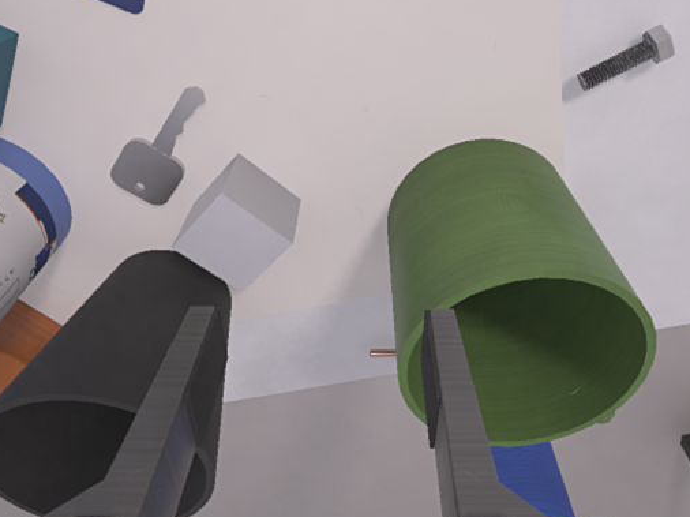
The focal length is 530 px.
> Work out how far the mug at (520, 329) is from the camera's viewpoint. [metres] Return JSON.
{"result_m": 0.237}
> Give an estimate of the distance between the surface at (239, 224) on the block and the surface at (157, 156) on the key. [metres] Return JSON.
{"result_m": 0.051}
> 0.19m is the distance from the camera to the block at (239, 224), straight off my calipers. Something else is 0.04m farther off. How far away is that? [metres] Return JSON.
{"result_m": 0.23}
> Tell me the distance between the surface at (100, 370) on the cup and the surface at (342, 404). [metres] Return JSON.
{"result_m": 1.204}
